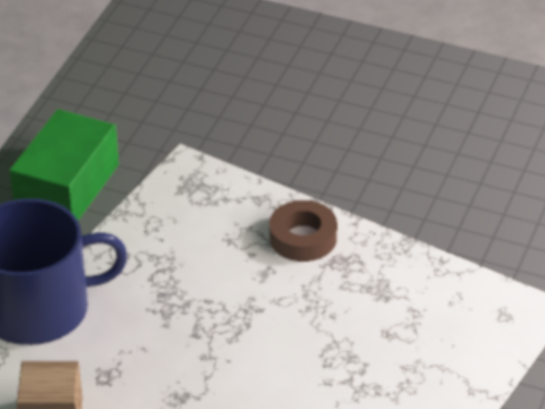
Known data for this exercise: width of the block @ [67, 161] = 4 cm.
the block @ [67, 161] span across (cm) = 4
